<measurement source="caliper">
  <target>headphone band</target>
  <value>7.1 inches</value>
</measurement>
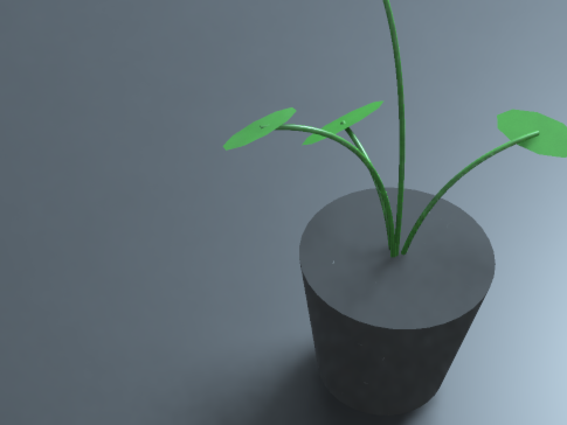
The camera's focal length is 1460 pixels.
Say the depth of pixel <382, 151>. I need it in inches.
52.8 inches

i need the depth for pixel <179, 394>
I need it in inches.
44.7 inches

